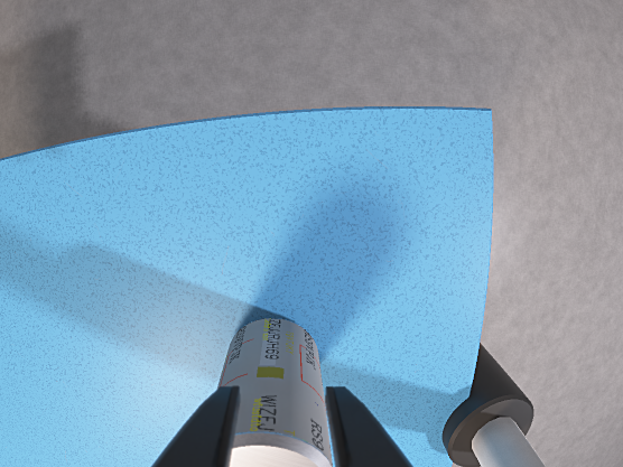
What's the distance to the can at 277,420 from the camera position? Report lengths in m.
about 0.15 meters
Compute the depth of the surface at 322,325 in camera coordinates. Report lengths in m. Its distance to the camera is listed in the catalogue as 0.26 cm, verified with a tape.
That 0.26 cm doesn't fit this picture. I'd estimate 0.259 meters.
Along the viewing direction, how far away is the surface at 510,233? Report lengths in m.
about 1.247 meters
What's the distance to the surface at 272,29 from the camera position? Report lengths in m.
about 1.047 meters
